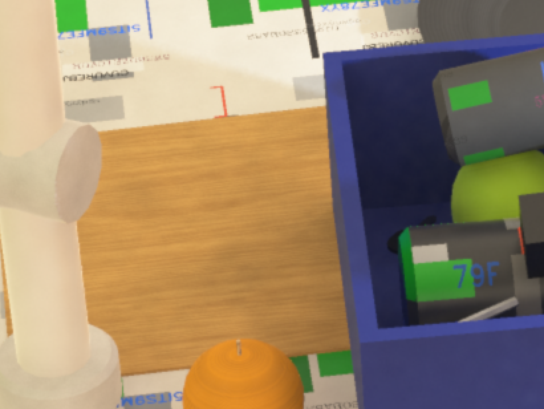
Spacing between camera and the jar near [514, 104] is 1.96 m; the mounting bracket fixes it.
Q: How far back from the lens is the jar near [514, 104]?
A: 1.96 m
